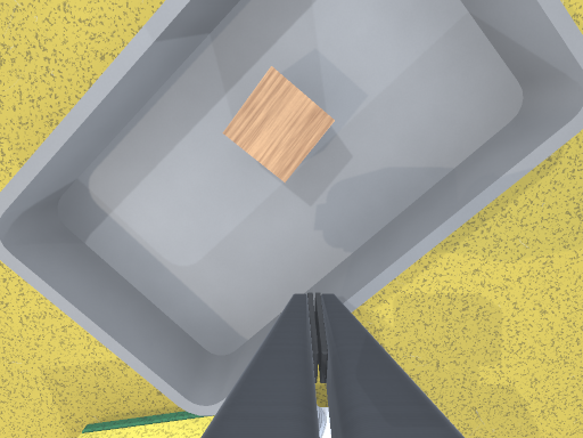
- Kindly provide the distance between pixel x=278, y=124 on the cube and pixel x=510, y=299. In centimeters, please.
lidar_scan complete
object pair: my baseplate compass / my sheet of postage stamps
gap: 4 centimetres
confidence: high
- 16.6 centimetres
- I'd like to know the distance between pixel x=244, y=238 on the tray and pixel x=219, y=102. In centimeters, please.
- 7.1 centimetres
